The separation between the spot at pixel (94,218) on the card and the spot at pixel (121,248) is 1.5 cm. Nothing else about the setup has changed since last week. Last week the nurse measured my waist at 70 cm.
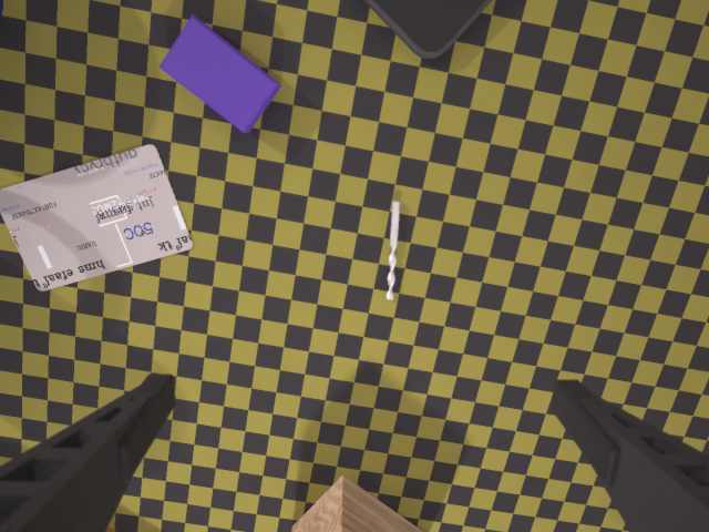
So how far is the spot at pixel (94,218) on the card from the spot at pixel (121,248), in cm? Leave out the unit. 1.5
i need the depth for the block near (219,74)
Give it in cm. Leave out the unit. 16.9
